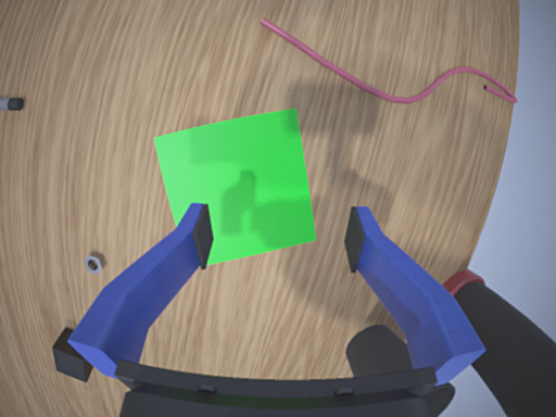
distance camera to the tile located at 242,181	8.3 in
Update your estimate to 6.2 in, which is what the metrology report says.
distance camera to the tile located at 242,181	6.2 in
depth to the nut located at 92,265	6 in
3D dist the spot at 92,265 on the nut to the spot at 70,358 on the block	3 in
